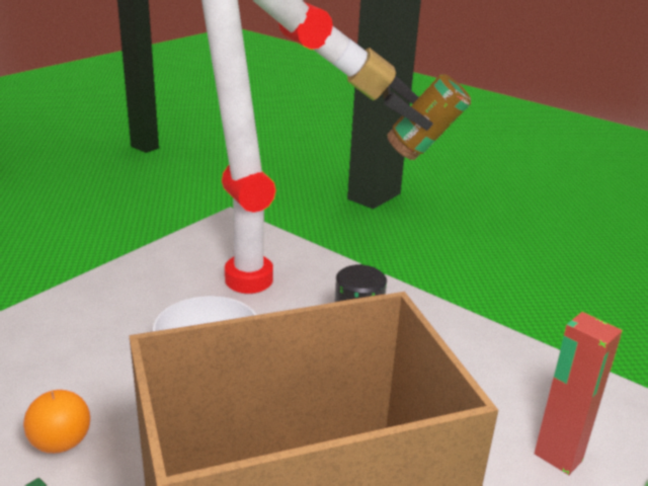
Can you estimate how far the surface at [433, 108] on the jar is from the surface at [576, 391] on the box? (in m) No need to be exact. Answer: 0.56 m
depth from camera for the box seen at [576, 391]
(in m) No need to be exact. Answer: 0.83 m
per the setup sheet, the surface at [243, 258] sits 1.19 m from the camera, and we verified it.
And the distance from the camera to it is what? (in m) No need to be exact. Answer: 1.19 m
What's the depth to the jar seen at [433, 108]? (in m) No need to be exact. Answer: 1.23 m
